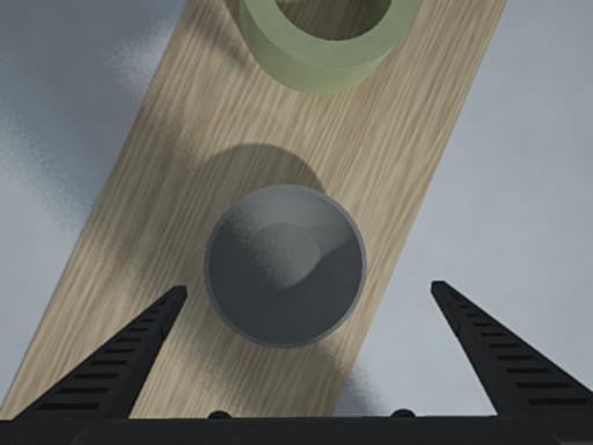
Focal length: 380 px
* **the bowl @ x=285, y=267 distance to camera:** 0.262 m
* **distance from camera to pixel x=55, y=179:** 0.246 m
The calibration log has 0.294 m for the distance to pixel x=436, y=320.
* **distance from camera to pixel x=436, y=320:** 0.294 m
